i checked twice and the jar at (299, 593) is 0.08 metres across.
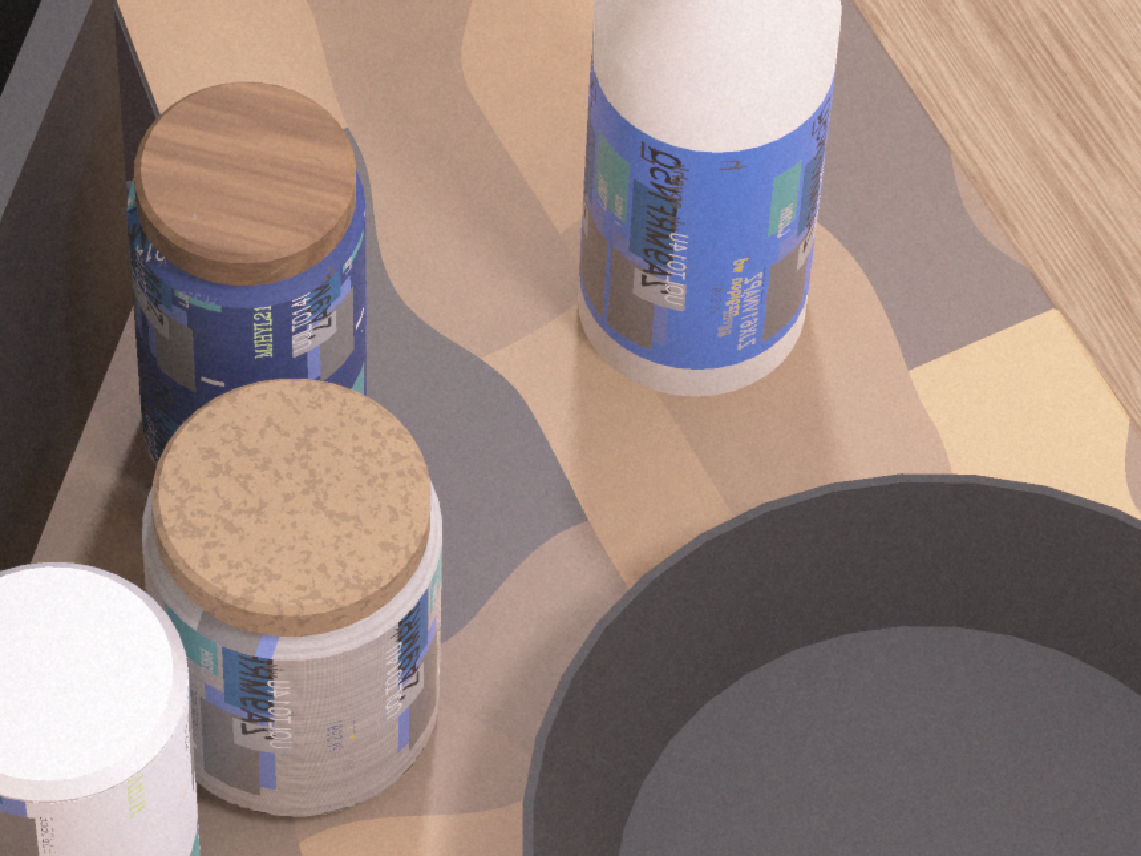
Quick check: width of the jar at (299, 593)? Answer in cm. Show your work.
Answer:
Physical size = 8.0 cm (given)
So the width is 8.0 cm.
